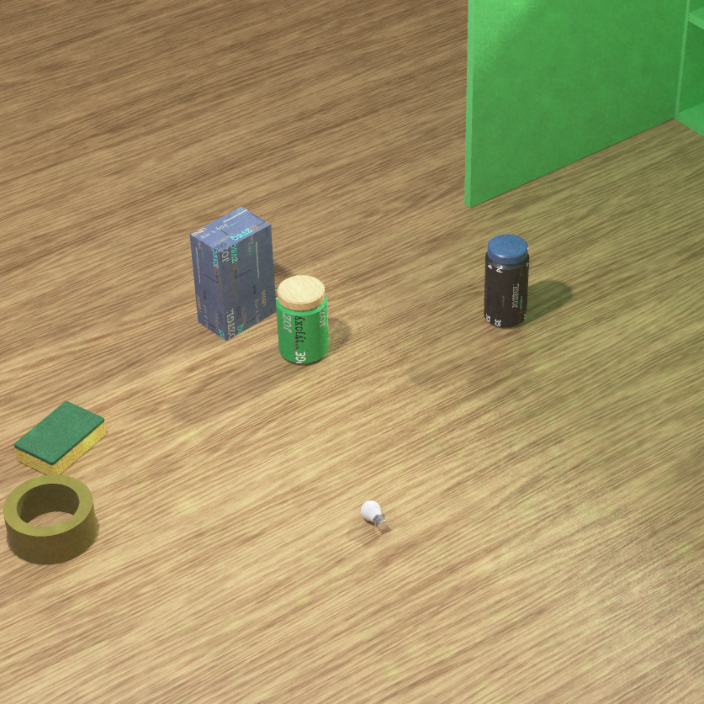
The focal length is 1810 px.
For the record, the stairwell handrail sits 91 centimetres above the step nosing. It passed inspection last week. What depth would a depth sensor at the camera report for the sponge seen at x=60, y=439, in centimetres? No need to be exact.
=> 233 centimetres.
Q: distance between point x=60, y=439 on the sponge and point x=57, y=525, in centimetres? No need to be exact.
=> 18 centimetres.
